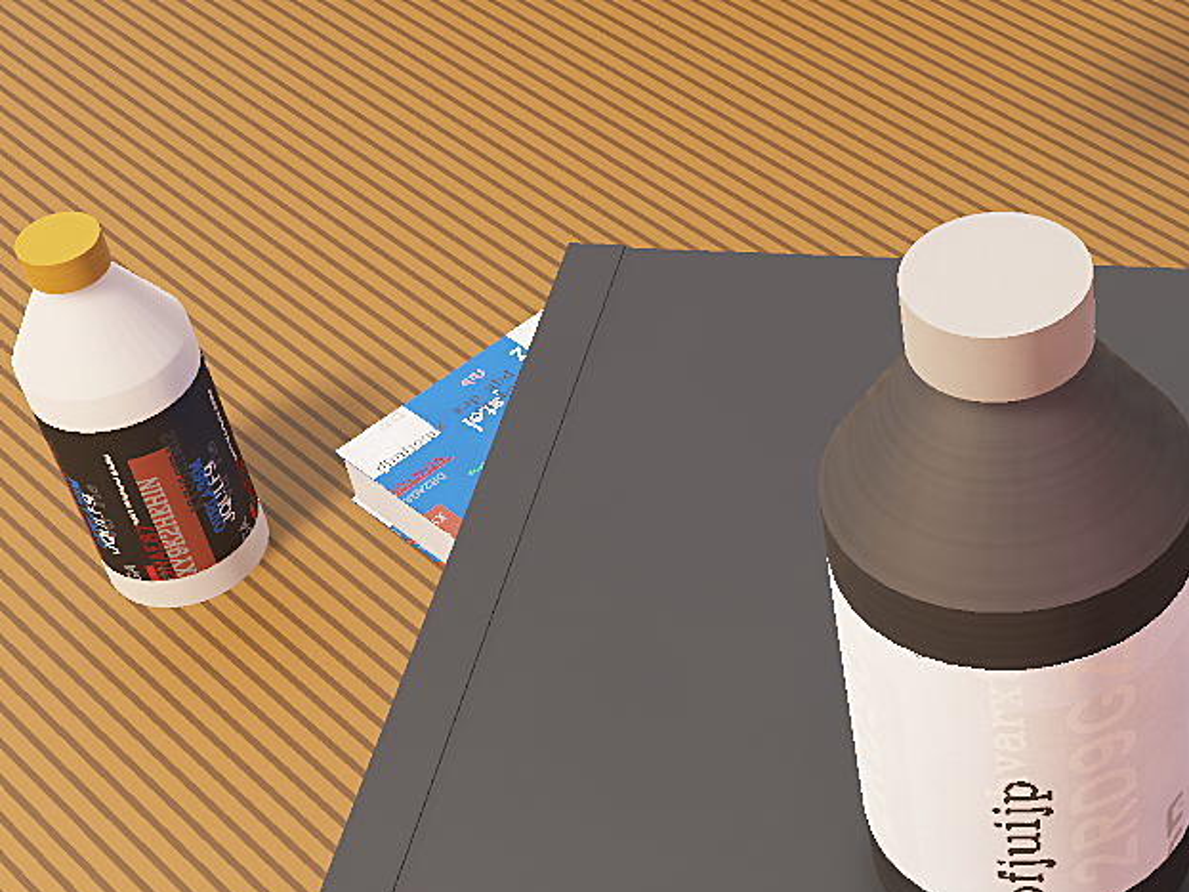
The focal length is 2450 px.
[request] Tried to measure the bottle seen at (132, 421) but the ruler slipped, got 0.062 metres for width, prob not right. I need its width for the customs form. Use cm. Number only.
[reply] 6.3
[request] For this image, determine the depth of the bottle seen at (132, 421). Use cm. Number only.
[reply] 88.6
